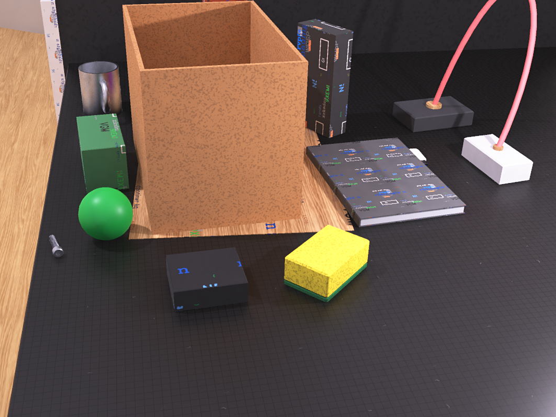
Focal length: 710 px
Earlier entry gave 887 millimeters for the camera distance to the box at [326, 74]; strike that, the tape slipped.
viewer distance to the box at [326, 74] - 1152 millimeters
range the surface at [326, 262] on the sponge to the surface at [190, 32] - 484 millimeters
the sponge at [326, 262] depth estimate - 807 millimeters
